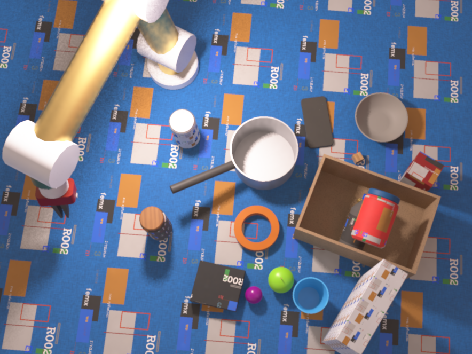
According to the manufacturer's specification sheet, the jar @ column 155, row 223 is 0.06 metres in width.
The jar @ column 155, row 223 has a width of 0.06 metres.
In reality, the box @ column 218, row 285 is 0.12 metres wide.
